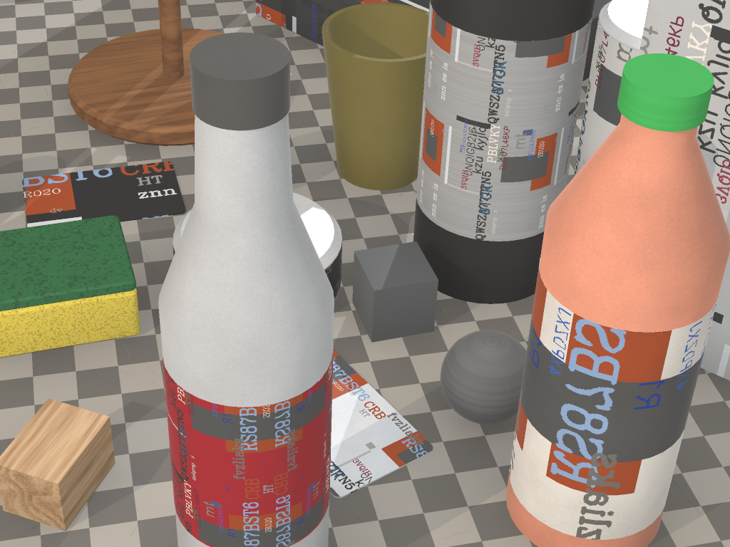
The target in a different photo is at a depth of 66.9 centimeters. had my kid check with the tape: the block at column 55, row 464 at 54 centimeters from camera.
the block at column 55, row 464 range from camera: 54 centimeters
